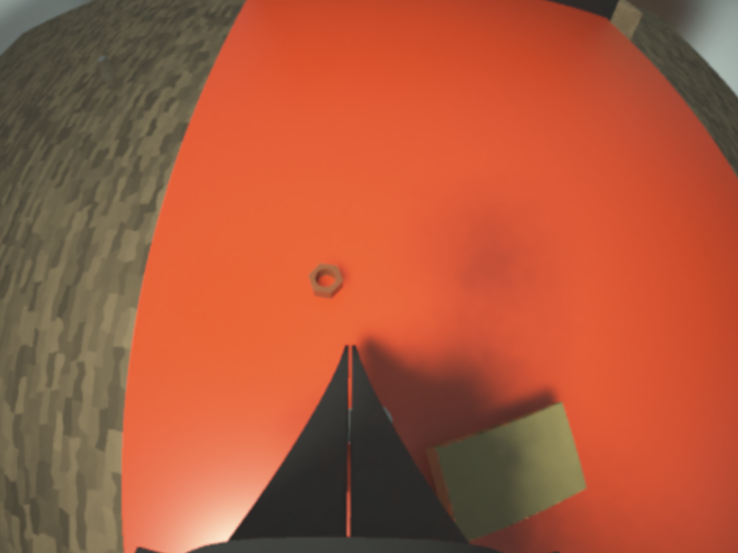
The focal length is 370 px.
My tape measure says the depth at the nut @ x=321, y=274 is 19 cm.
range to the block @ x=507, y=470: 13.2 cm
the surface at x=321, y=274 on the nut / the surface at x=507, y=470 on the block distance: 13.1 cm
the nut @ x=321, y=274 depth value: 19 cm
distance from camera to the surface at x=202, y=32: 187 cm
